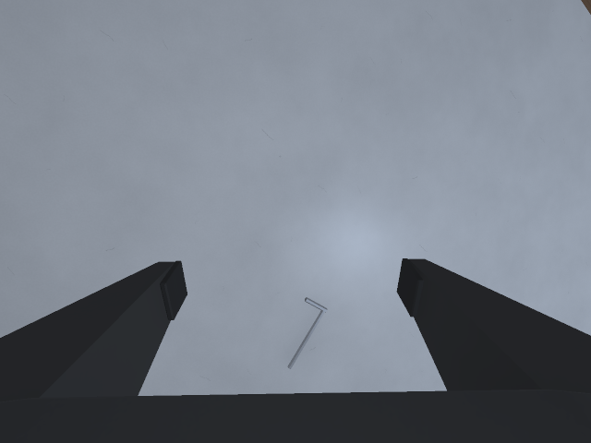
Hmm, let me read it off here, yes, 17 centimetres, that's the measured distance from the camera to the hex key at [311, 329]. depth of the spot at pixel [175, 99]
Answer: 13.8 centimetres
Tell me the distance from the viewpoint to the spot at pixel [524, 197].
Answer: 21 centimetres
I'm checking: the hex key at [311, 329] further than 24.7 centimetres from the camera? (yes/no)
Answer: no
